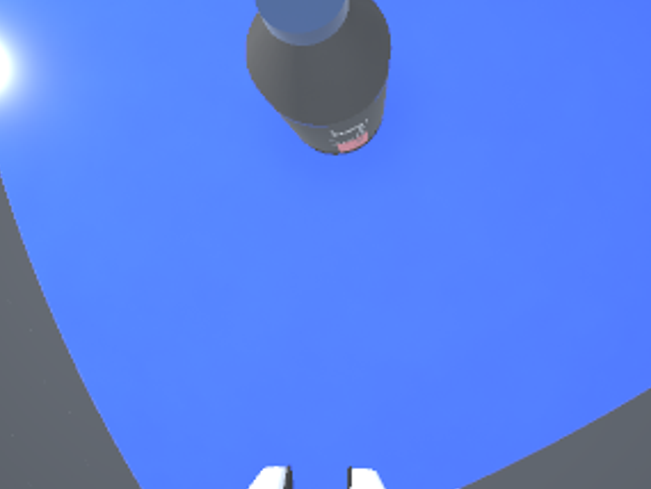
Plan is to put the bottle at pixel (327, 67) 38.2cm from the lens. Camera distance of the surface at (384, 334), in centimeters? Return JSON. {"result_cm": 36.7}
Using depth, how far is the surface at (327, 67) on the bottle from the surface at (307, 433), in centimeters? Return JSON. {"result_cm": 26.3}
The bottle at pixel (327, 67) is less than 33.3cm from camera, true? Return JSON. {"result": true}
